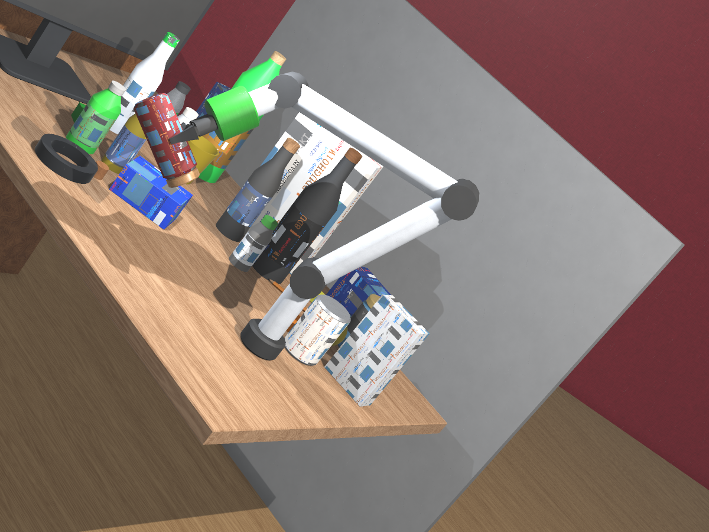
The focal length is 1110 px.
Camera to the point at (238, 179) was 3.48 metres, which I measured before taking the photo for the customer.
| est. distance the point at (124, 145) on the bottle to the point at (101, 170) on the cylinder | 0.1 metres |
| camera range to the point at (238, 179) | 3.48 metres |
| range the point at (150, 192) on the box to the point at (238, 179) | 1.08 metres |
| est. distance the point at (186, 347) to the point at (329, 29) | 1.57 metres |
